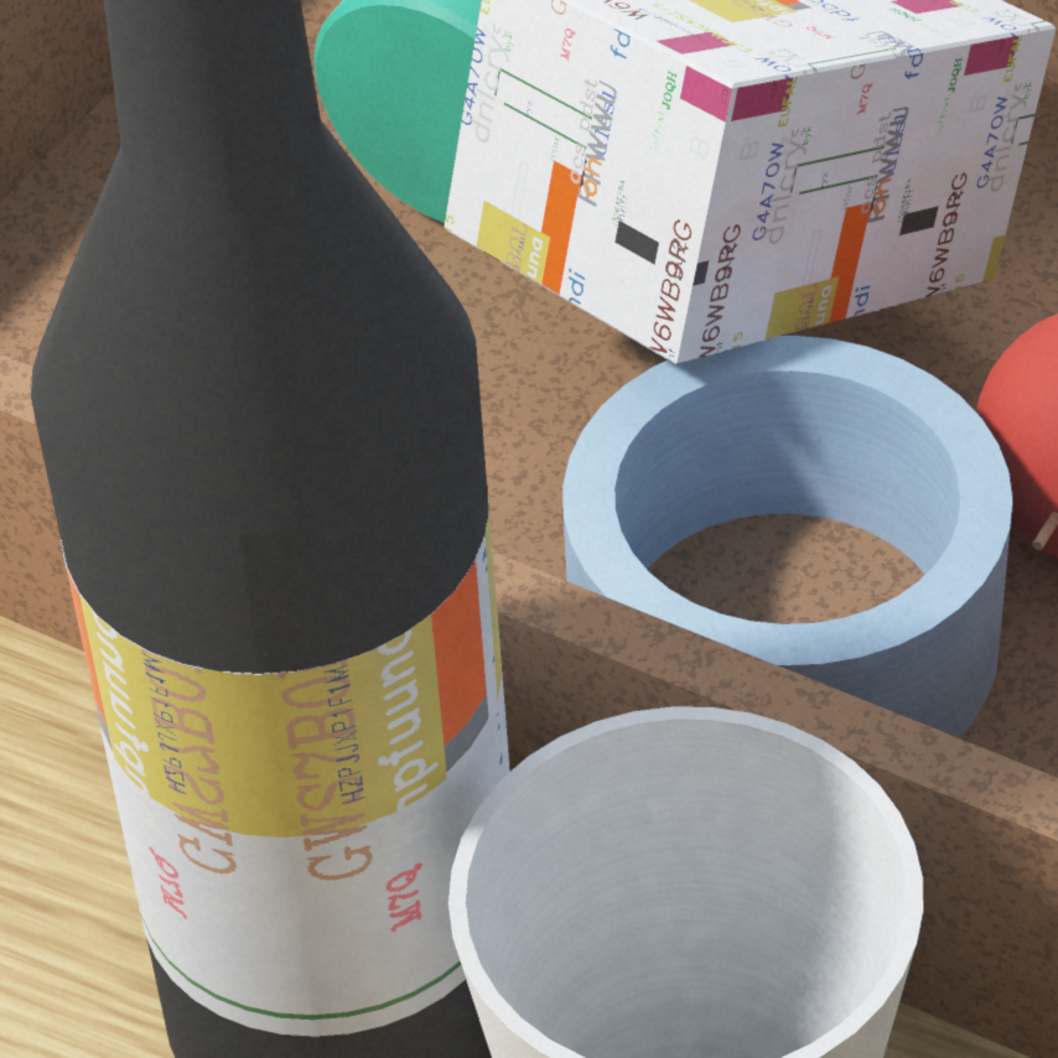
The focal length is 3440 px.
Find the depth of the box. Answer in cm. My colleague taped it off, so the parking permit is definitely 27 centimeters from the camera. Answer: About 74.9 centimeters from the camera.
